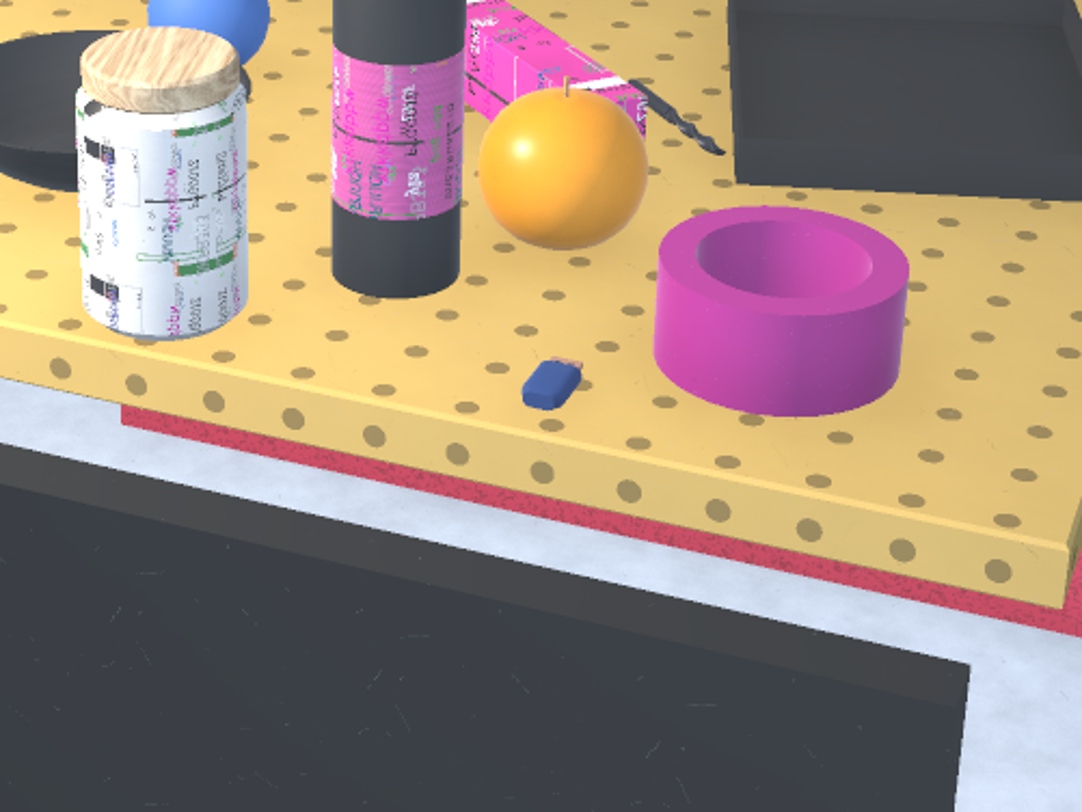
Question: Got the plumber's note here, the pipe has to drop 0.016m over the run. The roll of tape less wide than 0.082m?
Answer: No

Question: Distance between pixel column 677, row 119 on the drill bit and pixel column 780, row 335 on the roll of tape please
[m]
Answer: 0.304m

